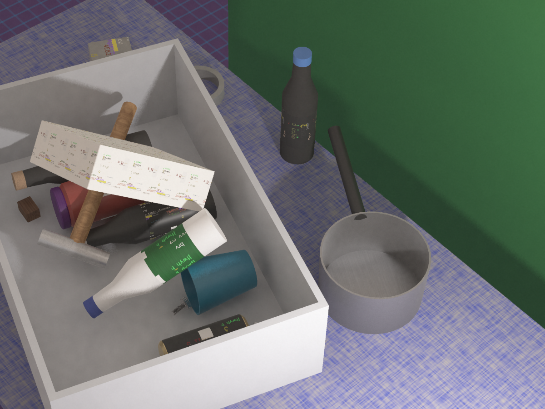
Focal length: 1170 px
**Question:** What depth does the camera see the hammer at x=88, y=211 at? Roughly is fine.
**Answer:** The camera is 185 cm from the hammer at x=88, y=211.

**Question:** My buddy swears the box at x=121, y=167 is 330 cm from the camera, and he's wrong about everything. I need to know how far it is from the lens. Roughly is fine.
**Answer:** I'd say 167 cm.

